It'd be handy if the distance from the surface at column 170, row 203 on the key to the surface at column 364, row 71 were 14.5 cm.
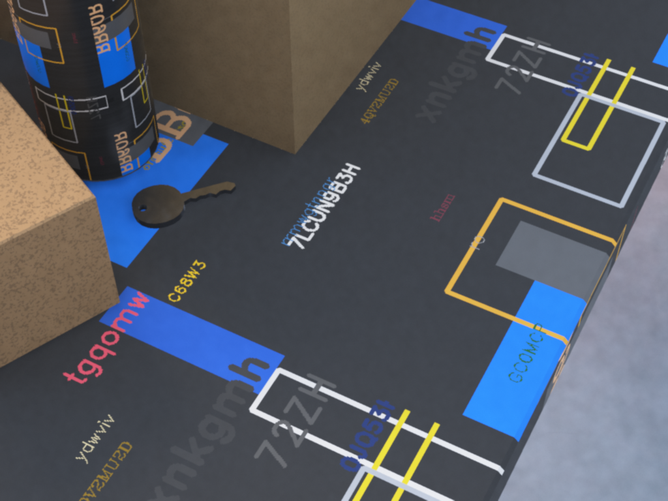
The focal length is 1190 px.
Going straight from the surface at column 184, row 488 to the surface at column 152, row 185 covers 16 cm.
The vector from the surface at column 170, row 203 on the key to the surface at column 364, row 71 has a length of 13 cm.
